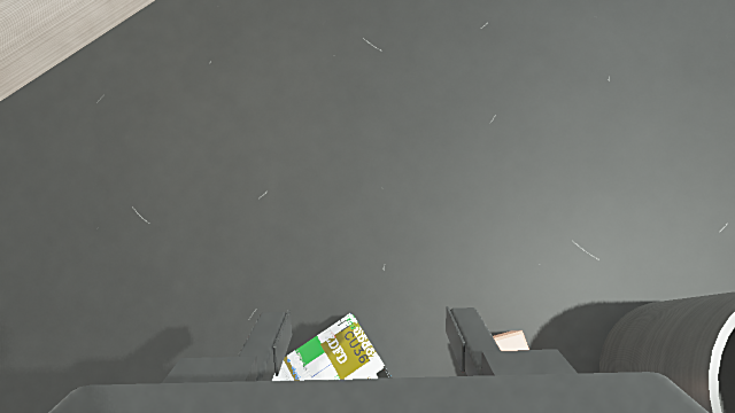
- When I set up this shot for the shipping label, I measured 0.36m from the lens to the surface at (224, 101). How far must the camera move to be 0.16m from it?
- 0.2m
